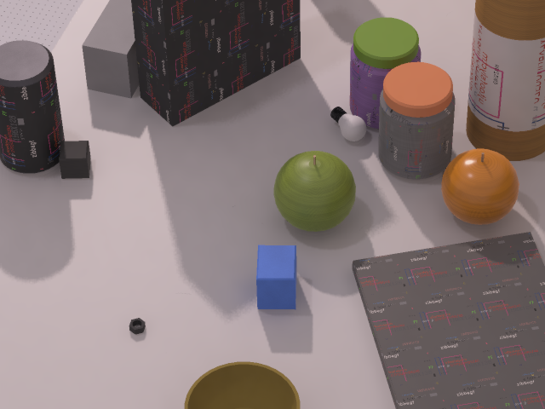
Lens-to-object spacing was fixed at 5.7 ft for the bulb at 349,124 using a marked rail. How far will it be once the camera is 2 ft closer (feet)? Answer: 3.7
